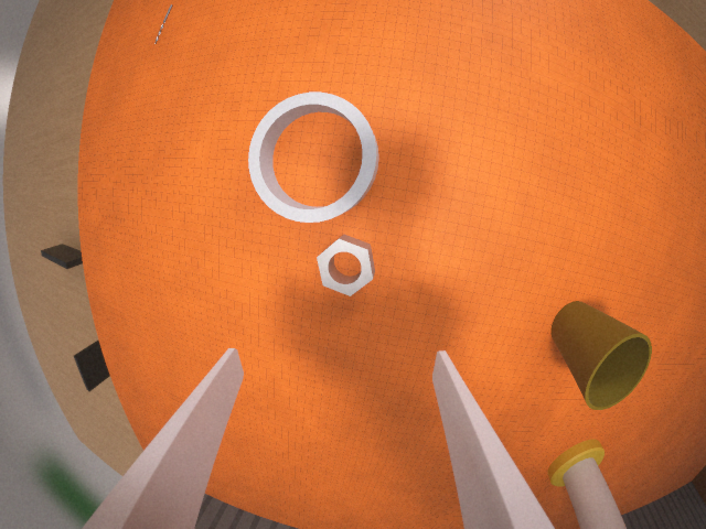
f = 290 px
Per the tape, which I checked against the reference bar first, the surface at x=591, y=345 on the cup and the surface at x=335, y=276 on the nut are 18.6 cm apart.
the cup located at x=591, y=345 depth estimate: 13.6 cm
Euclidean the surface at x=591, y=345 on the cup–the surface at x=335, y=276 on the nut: 18.6 cm
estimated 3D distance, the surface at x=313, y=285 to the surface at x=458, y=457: 17.1 cm
